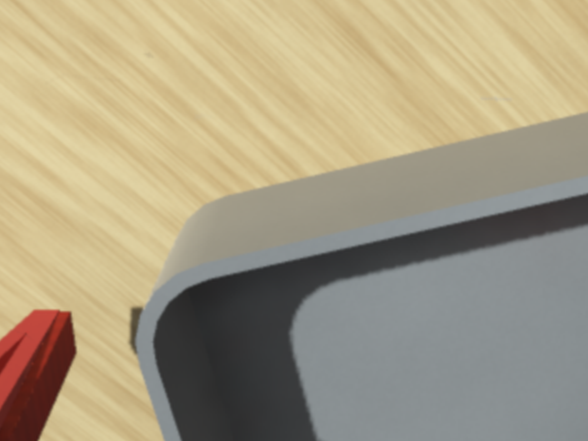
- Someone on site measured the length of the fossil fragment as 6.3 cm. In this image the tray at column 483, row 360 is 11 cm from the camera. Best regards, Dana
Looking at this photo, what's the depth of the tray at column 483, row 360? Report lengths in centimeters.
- 11 cm.
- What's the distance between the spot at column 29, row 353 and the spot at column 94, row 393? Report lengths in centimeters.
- Roughly 3 cm.
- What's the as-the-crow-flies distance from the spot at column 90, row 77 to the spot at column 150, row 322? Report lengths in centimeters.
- Roughly 3.5 cm.
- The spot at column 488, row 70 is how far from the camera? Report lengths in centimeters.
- Roughly 10 cm.
